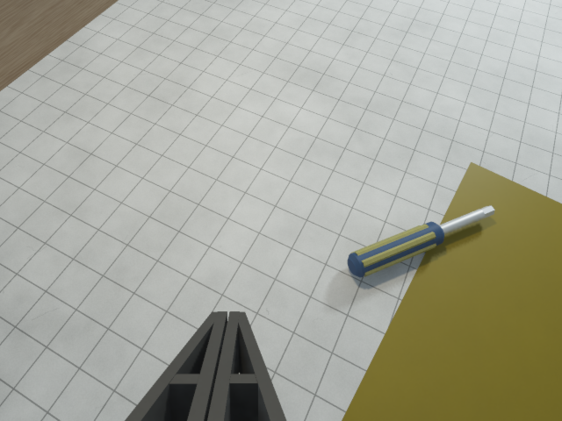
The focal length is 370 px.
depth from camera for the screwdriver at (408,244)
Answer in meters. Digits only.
0.263
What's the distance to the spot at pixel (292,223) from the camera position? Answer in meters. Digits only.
0.289
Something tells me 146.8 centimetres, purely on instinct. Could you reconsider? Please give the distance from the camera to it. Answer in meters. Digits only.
0.289
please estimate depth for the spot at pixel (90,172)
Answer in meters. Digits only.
0.303
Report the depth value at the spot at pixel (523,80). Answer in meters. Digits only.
0.389
